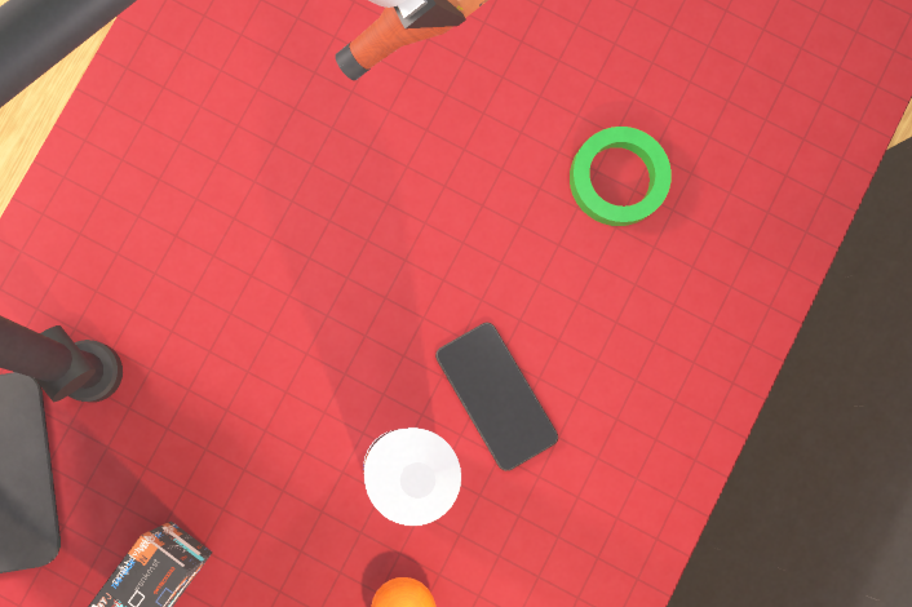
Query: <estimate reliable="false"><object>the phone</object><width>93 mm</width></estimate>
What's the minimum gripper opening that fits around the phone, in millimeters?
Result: Approx. 75 mm.
